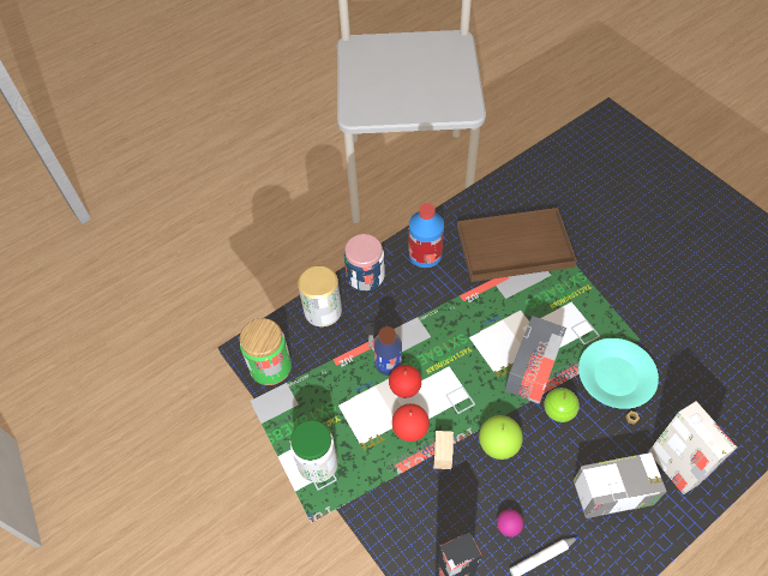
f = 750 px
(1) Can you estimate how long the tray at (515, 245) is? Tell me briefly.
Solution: It measures roughly 22cm.
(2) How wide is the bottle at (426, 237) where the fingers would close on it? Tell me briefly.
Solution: Something like 6.5cm.
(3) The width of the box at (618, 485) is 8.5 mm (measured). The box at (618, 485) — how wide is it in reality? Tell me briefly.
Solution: It looks closer to 8.5cm, so I'd double-check that 8.5 mm.
